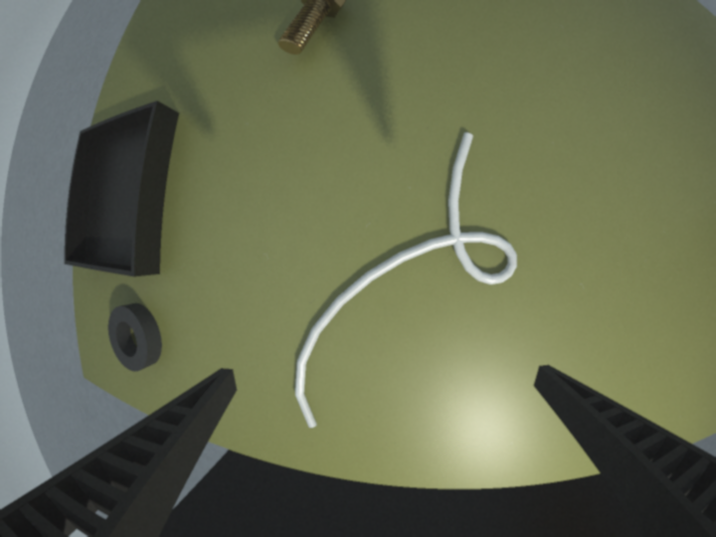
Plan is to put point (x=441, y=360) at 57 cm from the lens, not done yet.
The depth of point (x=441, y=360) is 18.2 cm.
